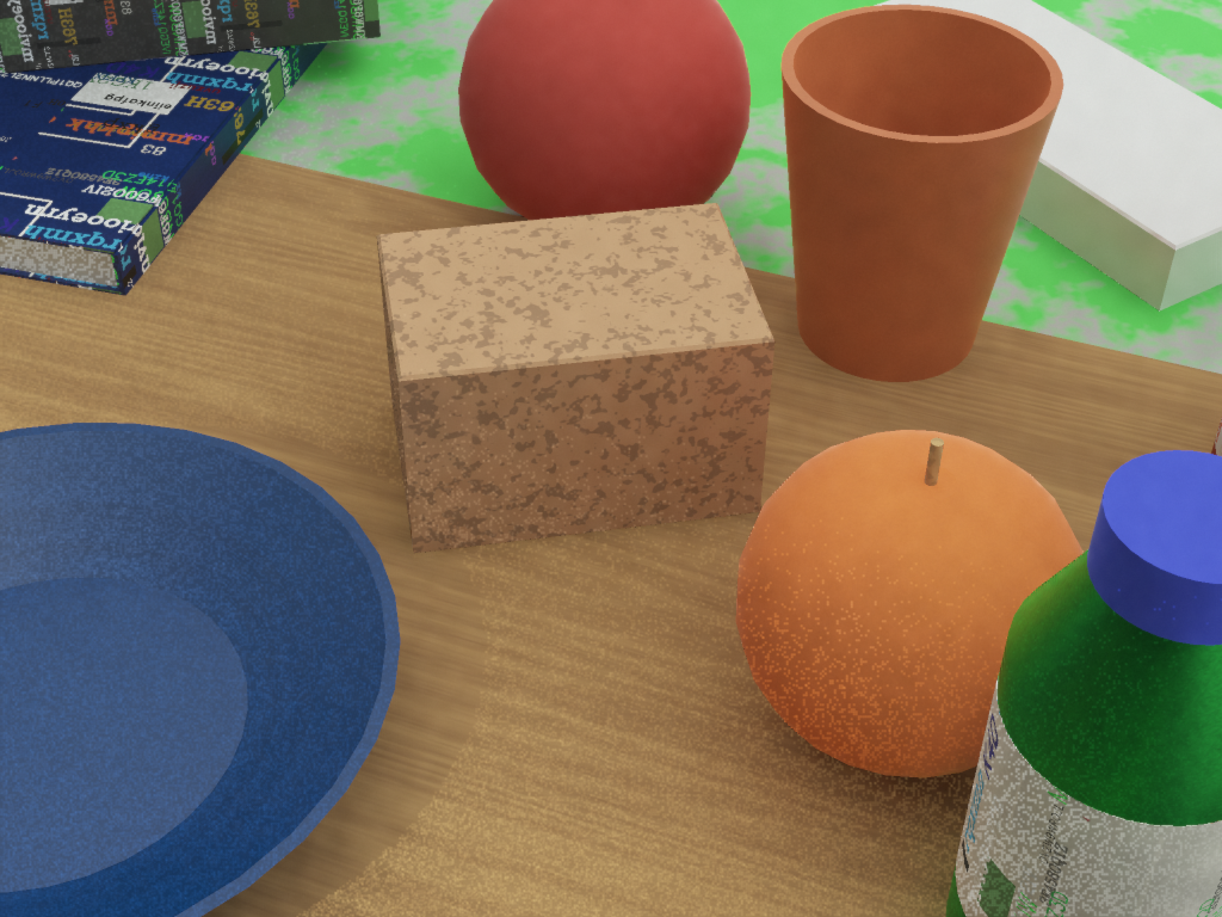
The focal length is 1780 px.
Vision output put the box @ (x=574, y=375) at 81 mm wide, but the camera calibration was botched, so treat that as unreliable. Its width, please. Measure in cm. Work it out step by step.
Depth: about 39.5 cm
Endpoints: (392, 394), (772, 357)
Apparent size = sqrt((772 - 392)^2 + (394 - 357)^2) = 382 px
Real size = depth * apparent size / focal length = 39.5 * 382 / 1780 = 8.5 cm
